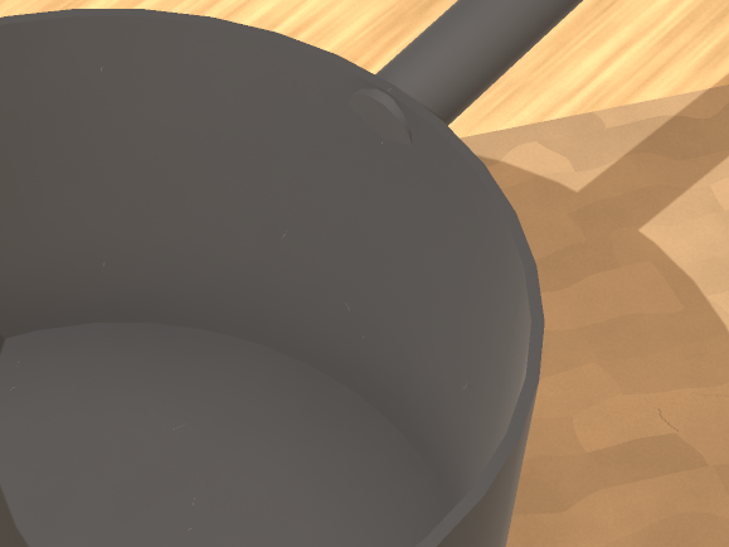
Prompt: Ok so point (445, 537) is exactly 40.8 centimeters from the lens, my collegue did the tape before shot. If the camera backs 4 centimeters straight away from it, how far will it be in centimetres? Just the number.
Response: 44.8

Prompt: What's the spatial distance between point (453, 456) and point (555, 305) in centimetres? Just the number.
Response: 7.8

